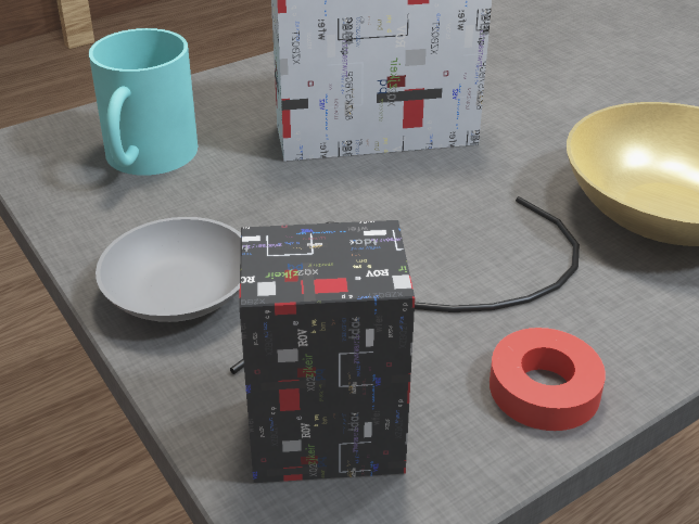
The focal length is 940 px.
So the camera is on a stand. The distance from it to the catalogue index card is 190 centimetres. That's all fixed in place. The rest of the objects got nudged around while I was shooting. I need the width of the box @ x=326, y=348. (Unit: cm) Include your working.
Distance from the camera ≈ 46.8 cm
Edge pixels: (243, 355), (411, 347)
Apparent size = sqrt((411 - 243)^2 + (355 - 347)^2) = 168 px
True size = distance from the camera * apparent size / focal length = 46.8 * 168 / 940 = 8.4 cm
